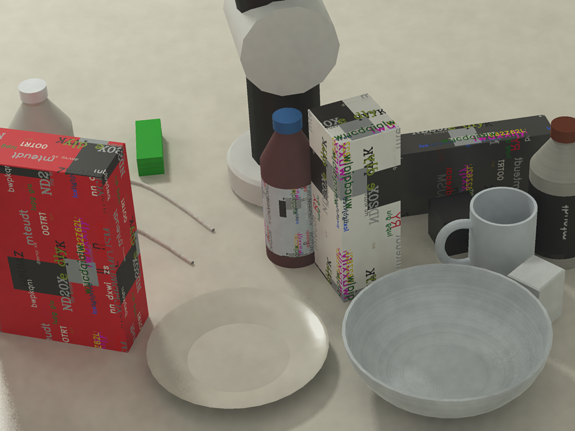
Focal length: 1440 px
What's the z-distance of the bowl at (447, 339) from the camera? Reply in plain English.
It's 1.4 meters away.

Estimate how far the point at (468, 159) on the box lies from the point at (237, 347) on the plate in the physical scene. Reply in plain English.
Roughly 0.3 meters.

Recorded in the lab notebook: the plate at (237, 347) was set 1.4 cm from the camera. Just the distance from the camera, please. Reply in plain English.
About 1.4 meters, going by the photo. Is 1.4 cm a typo?

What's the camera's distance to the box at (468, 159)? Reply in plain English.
Roughly 1.6 meters from the viewpoint.

